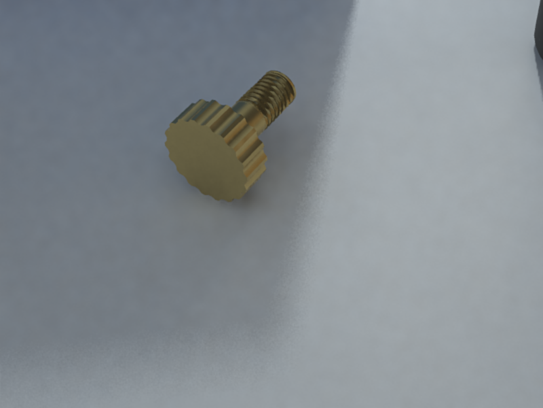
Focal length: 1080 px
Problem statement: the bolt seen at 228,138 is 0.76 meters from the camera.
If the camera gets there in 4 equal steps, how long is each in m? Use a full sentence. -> That would be 0.19 meters.
